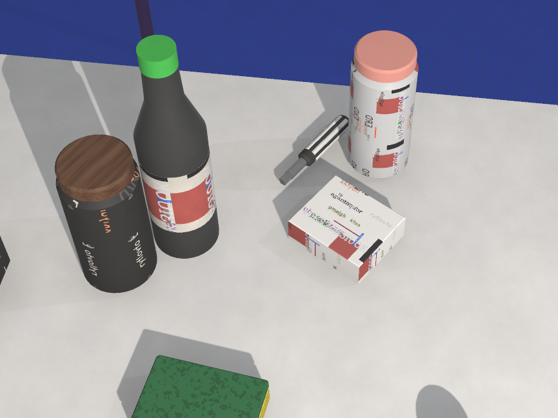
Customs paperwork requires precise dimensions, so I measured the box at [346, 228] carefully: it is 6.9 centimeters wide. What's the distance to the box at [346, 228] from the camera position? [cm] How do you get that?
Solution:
Physical size: about 6.9 cm (given)
Edges: (307, 202), (385, 253)
Size in pixels = sqrt((385 - 307)^2 + (253 - 202)^2) = 93 px
Focal length: about 970 px
Depth = focal length * physical size / size in pixels = 970 * 6.9 / 93 = 72.0 cm
